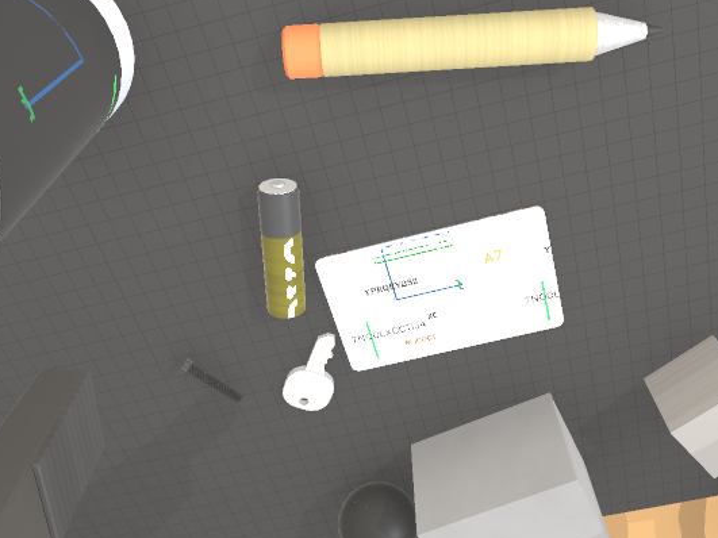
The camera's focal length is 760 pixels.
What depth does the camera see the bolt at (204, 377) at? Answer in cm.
30.5 centimetres.
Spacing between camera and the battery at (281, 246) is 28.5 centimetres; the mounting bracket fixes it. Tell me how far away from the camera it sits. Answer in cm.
28.5 centimetres.
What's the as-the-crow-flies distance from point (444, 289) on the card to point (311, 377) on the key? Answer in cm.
7 centimetres.
